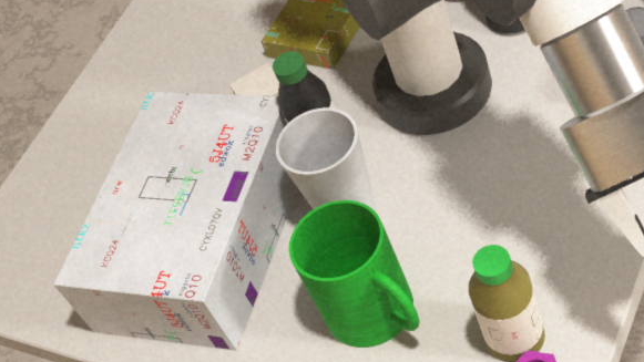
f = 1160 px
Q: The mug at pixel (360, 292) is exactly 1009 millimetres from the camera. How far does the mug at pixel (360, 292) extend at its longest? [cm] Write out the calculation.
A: Depth = 100.9 cm, as given
Endpoints: (321, 206), (380, 344)
Size in the image = √((380 − 321)² + (344 − 206)²) = 150 px
Real size = depth × size in the image / focal length = 100.9 × 150 / 1160 = 13.0 cm
